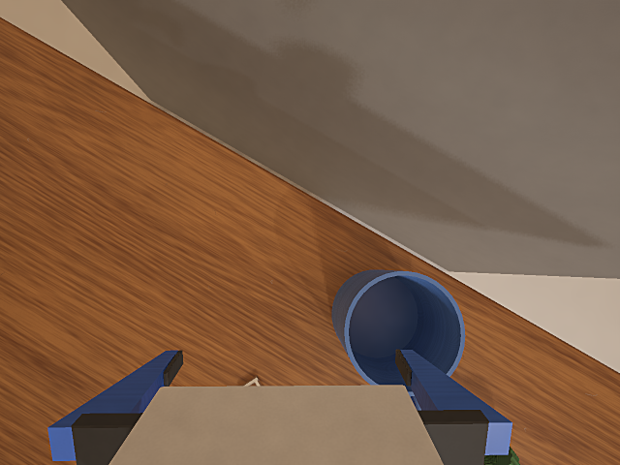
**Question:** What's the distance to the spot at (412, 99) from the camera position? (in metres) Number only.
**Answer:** 0.393

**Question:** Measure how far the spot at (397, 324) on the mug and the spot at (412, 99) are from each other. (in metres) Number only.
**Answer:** 0.275

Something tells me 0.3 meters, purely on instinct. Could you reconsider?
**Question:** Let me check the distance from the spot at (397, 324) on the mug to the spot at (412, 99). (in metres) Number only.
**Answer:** 0.275

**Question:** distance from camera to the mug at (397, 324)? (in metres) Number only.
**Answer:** 0.294

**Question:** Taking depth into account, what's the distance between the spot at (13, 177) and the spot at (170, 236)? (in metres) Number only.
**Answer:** 0.161

